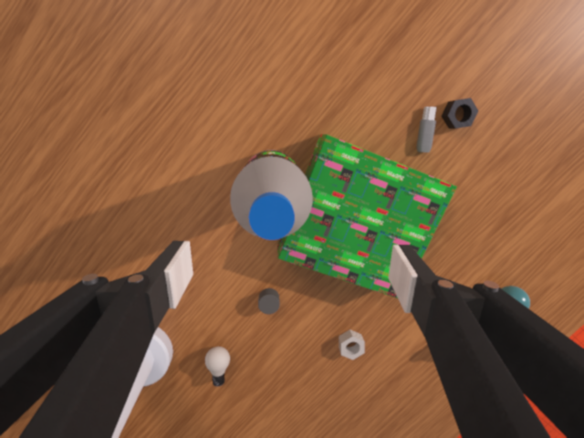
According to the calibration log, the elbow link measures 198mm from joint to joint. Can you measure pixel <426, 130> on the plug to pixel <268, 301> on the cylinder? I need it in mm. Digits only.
287
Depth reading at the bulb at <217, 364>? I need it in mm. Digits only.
441
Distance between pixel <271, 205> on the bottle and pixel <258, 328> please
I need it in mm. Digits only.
297
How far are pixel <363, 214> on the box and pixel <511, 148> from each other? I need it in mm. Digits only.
216
